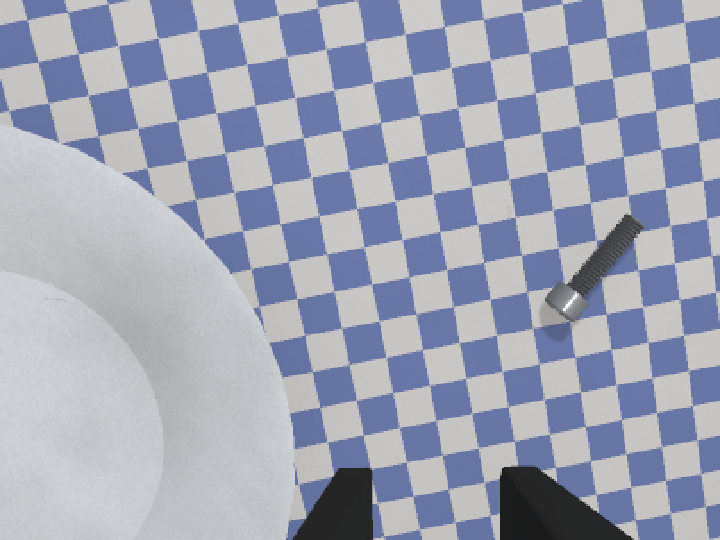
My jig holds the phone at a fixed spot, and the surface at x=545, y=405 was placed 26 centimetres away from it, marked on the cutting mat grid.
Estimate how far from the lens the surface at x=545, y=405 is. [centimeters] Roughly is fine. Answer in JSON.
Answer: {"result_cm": 26}
